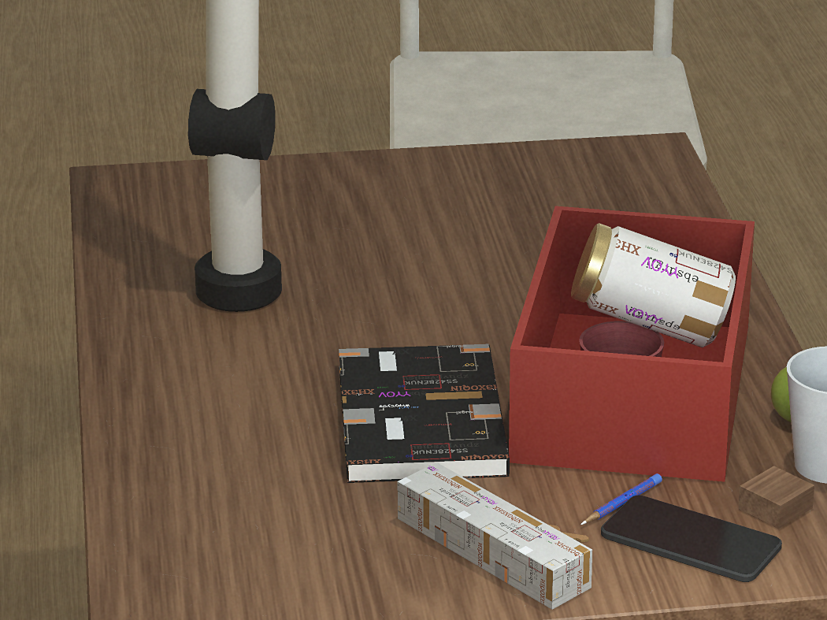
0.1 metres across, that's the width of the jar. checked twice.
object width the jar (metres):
0.1
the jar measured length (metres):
0.18
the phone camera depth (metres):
2.89
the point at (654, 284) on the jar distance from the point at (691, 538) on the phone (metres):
0.33
